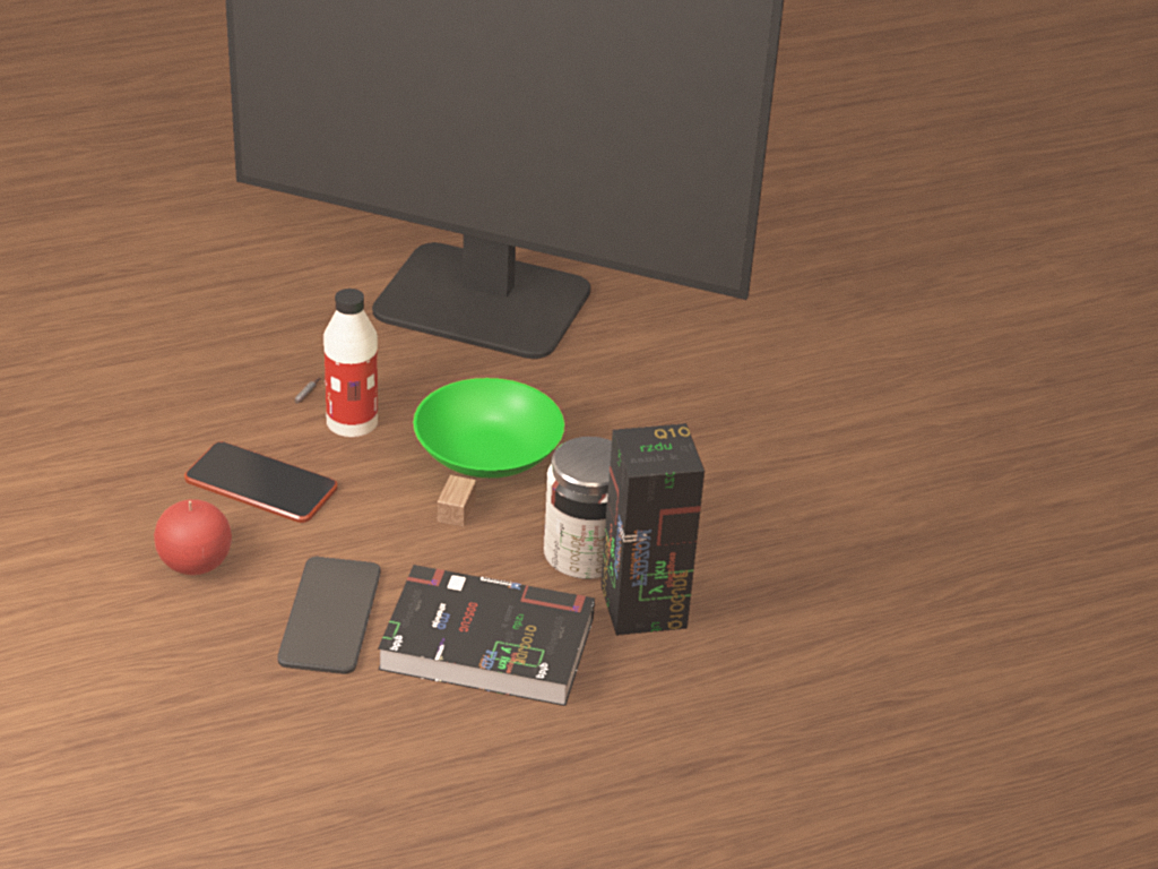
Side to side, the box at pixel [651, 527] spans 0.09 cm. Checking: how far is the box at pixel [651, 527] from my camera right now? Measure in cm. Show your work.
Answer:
0.09 cm can't be right, so I'll go by the picture.
Real size: about 9.0 cm
Edge pixels: (605, 526), (696, 532)
Size in pixels = sqrt((696 - 605)^2 + (532 - 526)^2) = 91 px
Focal length: about 2170 px
Depth = focal length * real size / size in pixels = 2170 * 9.0 / 91 = 214.6 cm
